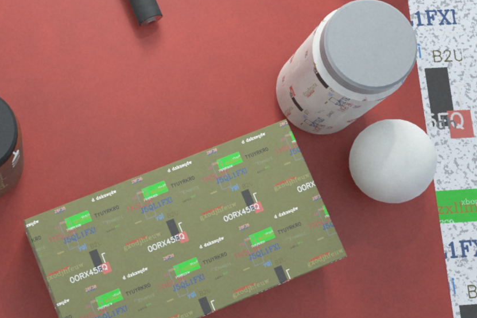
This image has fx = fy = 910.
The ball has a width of 65 mm.
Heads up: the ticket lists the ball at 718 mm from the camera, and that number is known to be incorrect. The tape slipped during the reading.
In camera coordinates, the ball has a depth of 687 mm.
